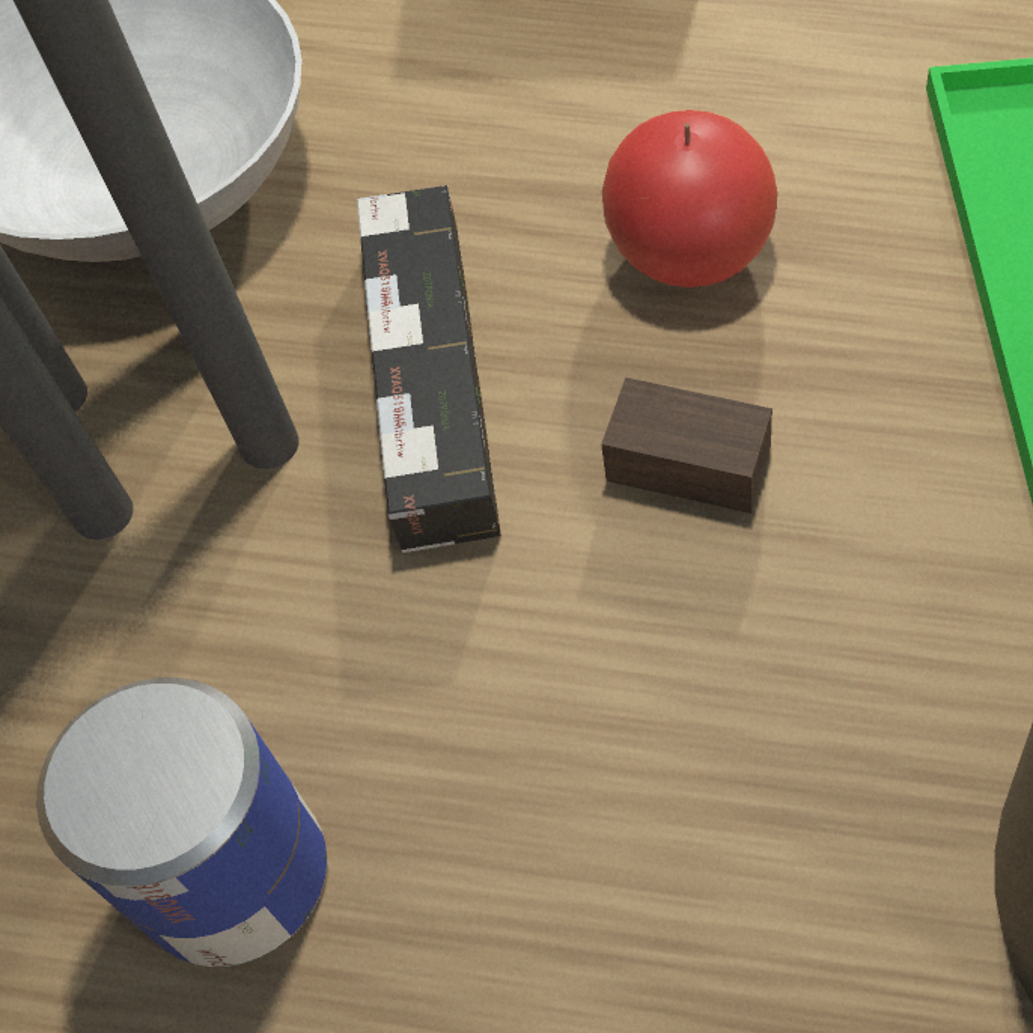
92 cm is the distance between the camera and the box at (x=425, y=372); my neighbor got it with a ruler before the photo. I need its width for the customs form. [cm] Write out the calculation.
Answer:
Depth: about 92.0 cm (from the question)
Edges: (374, 376), (474, 362)
Apparent size = sqrt((474 - 374)^2 + (376 - 362)^2) = 101 px
Focal length: about 1560 px
Real size = depth * apparent size / focal length = 92.0 * 101 / 1560 = 6.0 cm
